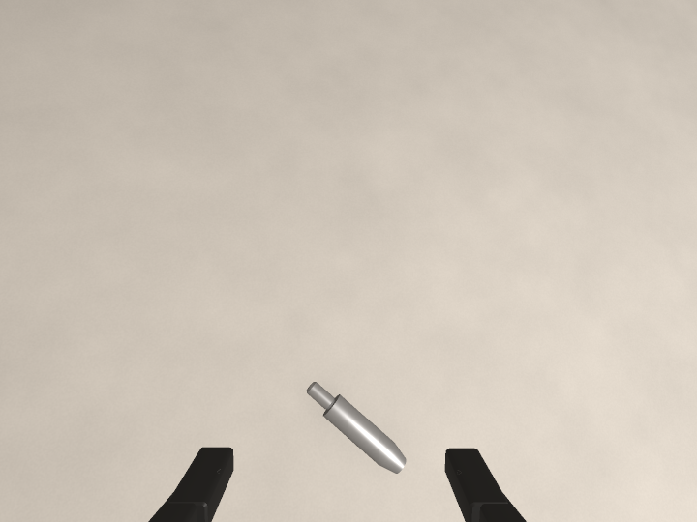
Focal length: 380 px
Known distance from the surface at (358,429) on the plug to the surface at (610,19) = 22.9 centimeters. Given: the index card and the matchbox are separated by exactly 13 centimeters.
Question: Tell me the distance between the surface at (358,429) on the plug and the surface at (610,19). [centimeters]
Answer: 22.9 centimeters

